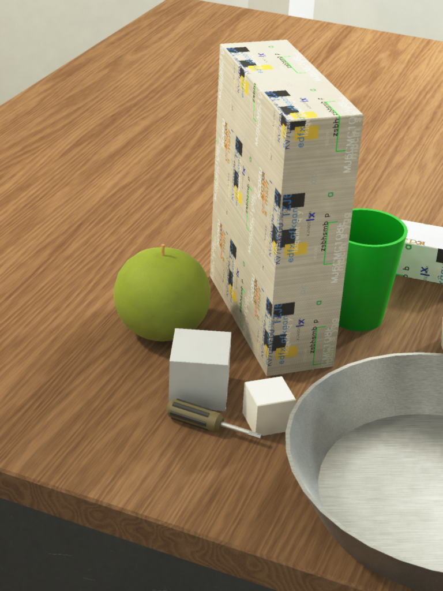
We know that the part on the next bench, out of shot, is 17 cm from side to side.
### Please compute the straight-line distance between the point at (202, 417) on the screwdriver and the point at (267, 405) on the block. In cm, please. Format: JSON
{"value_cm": 5.2}

